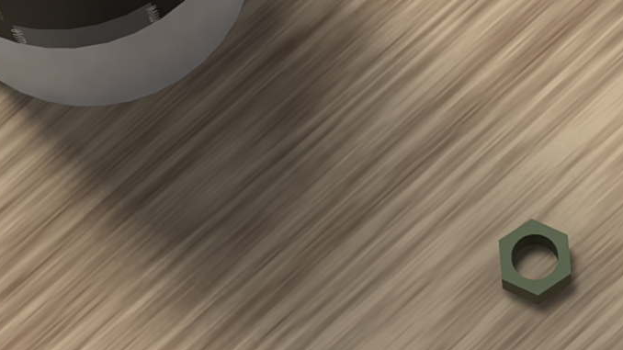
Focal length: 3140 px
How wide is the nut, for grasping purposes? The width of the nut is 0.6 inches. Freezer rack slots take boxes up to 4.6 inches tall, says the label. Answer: 0.6 inches
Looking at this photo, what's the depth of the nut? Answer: approx. 27.8 inches
